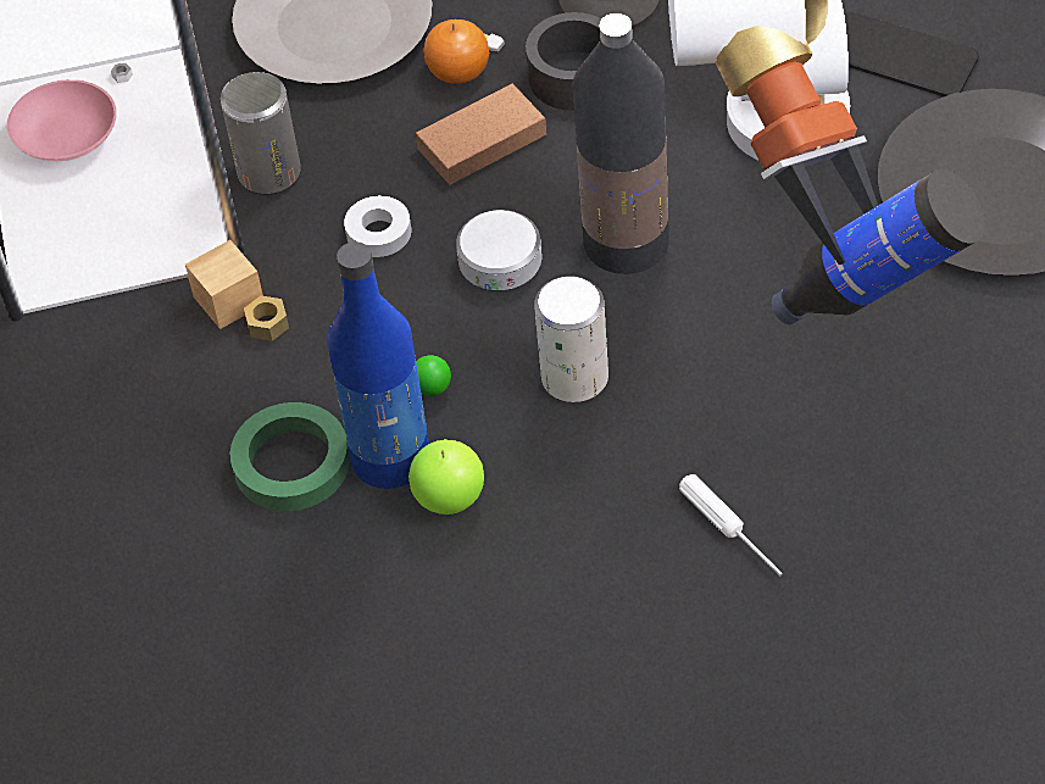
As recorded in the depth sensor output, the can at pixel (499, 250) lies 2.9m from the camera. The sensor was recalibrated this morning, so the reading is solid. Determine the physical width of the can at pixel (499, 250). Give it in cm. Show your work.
Distance = 290.0 cm (from the question)
Opposite edges: (457, 256), (540, 244)
Size in the image = sqrt((540 - 457)^2 + (256 - 244)^2) = 84 px
Focal length ≈ 2530 px
Actual size = distance * size in the image / focal length = 290.0 * 84 / 2530 = 9.6 cm
